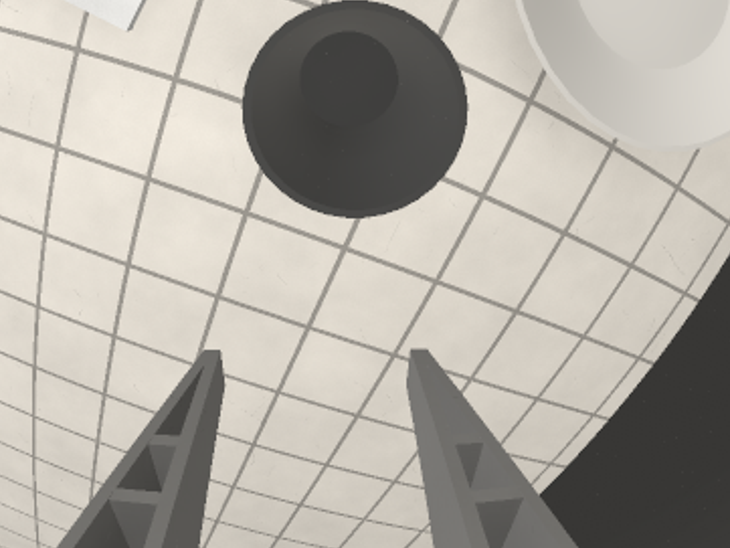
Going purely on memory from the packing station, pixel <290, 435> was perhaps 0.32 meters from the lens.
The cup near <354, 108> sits 0.24 meters from the camera.
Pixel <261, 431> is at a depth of 0.34 meters.
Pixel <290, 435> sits 0.34 meters from the camera.
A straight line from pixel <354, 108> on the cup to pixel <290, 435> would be 0.22 meters long.
